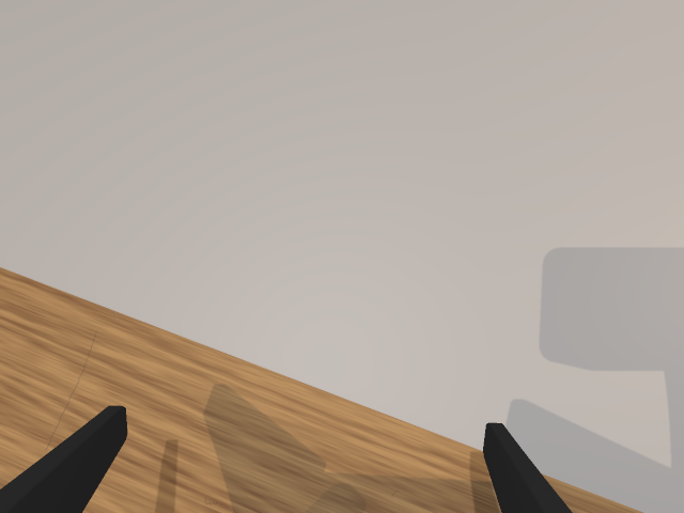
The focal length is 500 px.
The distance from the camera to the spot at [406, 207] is 20.8 centimeters.
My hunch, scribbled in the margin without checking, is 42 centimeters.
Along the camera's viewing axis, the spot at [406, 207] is 20.8 centimeters out.
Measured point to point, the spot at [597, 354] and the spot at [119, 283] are 18.6 centimeters apart.
